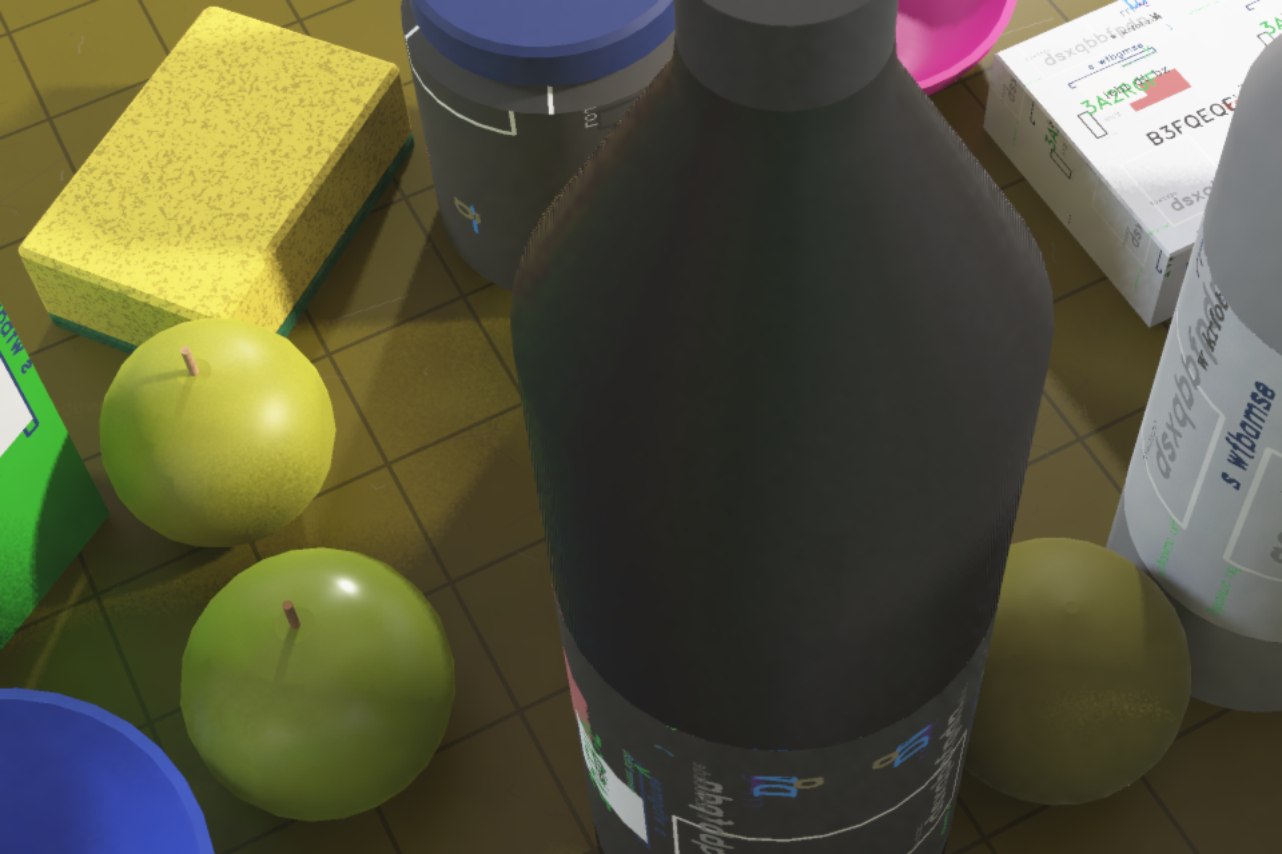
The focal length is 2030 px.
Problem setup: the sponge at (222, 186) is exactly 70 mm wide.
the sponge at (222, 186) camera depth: 535 mm
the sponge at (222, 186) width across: 70 mm
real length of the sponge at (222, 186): 104 mm
